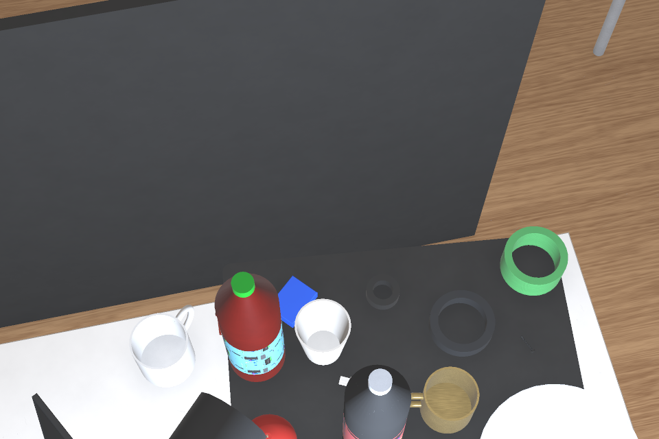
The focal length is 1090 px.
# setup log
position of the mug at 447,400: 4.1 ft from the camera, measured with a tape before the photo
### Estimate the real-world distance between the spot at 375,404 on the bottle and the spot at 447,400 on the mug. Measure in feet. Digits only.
0.8

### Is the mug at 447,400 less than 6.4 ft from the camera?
yep

